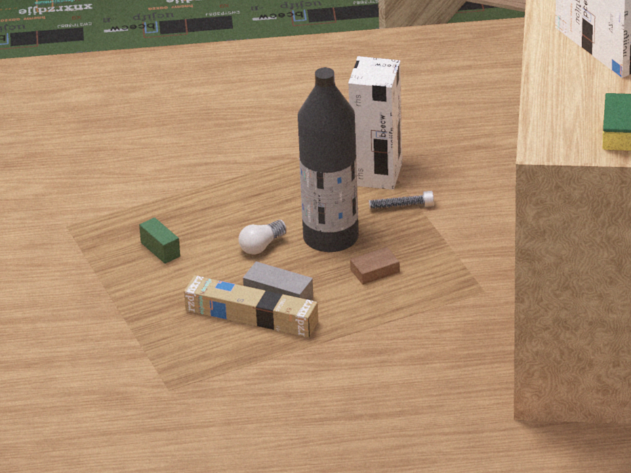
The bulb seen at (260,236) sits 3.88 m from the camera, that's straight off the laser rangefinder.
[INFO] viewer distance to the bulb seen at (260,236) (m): 3.88
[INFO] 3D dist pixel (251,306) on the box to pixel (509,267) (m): 0.33
